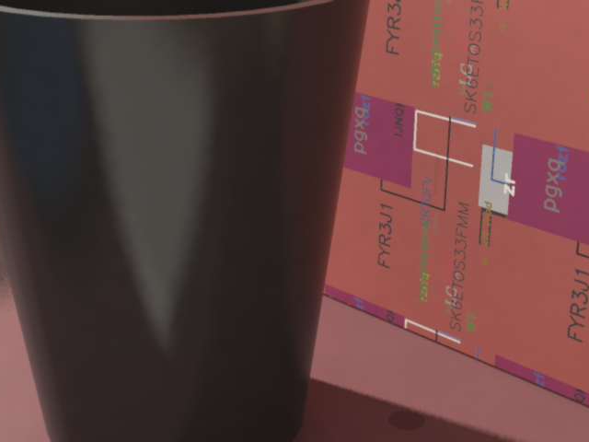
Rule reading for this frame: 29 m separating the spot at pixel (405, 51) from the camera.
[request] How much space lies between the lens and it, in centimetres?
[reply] That 29 m doesn't fit this picture. I'd estimate 29 cm.
